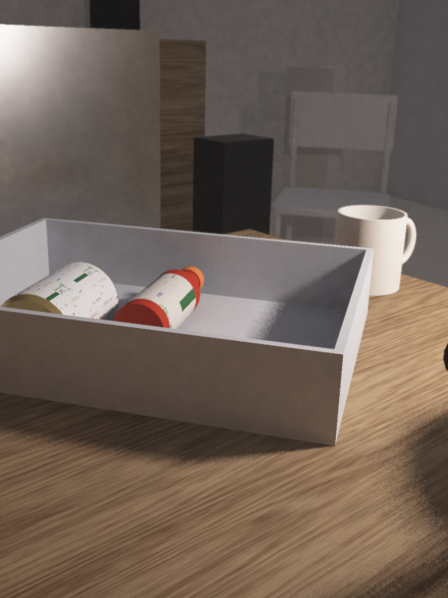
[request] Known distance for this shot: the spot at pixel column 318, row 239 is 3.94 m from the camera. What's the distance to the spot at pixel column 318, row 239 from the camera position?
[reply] 3.94 m
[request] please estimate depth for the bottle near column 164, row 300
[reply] 0.779 m
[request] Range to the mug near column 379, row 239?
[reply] 0.958 m
